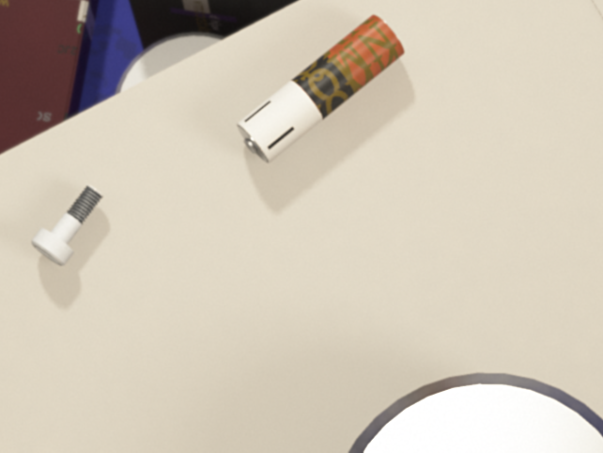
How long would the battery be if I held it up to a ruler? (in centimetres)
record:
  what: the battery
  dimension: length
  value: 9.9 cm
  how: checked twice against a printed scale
9.9 cm
